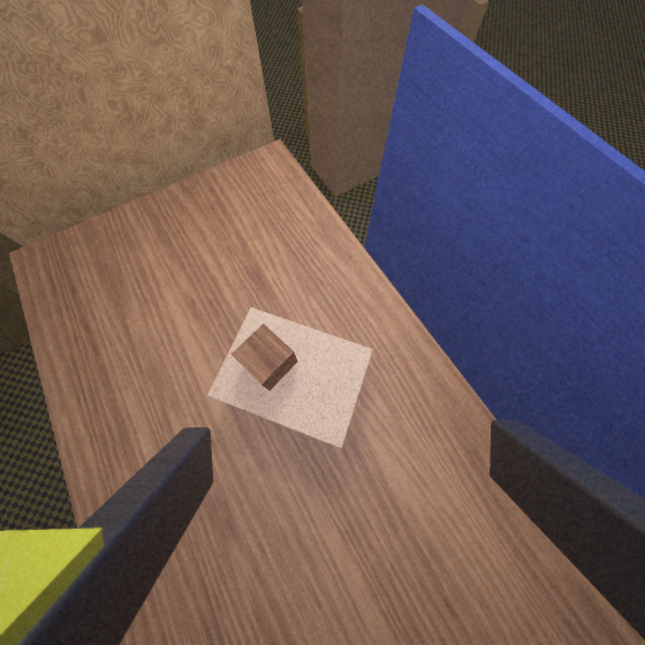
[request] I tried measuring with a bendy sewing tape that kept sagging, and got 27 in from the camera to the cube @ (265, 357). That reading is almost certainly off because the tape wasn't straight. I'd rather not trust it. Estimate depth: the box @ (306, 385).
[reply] The distance between the lens and the box @ (306, 385) is 14 in.
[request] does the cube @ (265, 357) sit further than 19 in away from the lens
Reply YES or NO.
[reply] NO.
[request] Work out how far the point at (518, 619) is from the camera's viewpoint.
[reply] Relative to the camera, the point at (518, 619) sits at a depth of 13 in.
